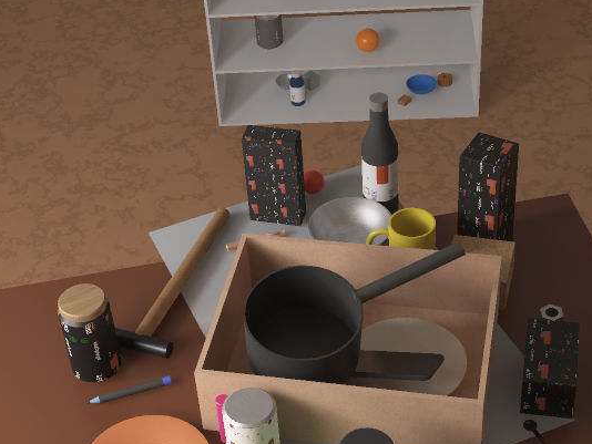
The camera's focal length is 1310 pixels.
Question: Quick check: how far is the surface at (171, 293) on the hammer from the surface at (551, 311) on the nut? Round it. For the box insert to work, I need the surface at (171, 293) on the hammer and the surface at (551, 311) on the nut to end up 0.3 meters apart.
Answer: About 0.6 meters

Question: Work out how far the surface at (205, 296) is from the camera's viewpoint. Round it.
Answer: About 2.1 meters

